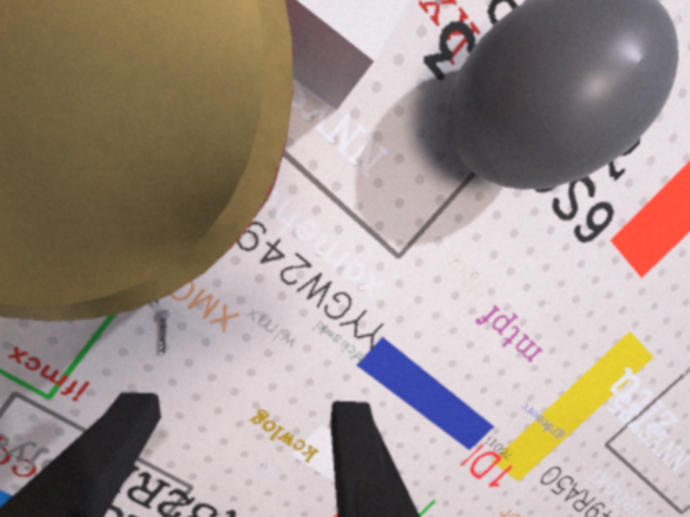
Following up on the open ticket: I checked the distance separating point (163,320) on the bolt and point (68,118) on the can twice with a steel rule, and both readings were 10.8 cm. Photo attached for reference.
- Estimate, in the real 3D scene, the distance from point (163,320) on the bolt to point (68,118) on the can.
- 10.8 cm
